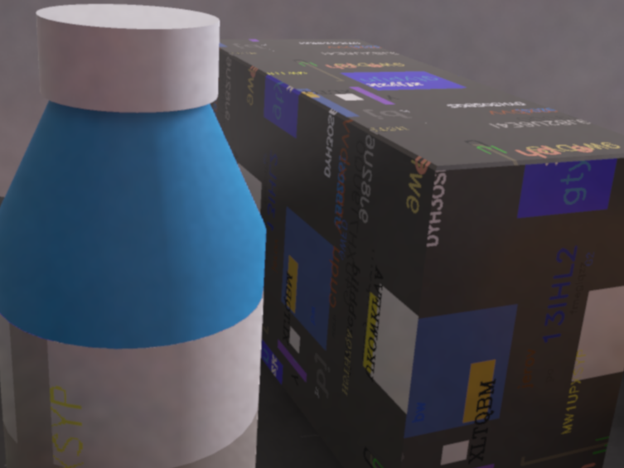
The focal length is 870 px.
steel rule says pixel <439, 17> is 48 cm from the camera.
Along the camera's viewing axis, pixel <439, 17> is 48 cm out.
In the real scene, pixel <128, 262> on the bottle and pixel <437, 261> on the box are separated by 7 cm, point to point.
